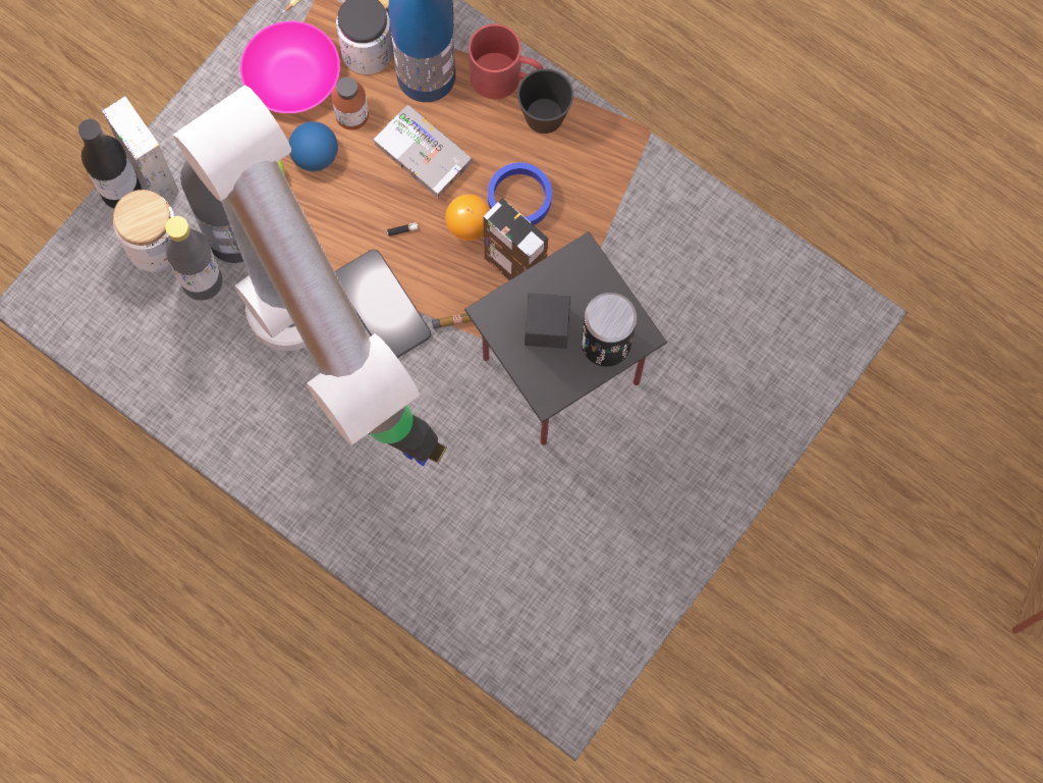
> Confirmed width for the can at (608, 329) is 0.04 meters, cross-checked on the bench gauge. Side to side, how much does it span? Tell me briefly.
0.04 meters
